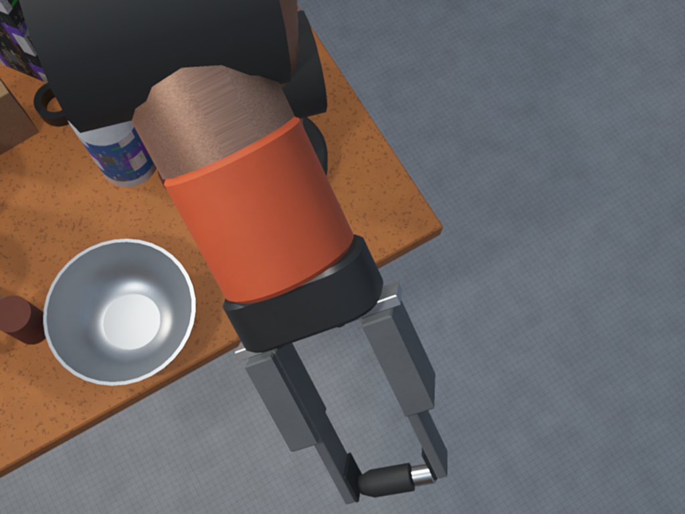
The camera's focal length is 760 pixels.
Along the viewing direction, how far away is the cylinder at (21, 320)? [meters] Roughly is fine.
0.75 m
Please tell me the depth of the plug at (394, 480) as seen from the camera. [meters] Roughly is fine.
0.43 m
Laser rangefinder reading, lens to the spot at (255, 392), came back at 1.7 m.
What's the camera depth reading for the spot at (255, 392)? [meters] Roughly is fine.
1.7 m
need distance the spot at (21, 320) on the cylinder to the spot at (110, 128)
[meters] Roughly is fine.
0.21 m
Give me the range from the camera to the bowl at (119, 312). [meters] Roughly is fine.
0.8 m
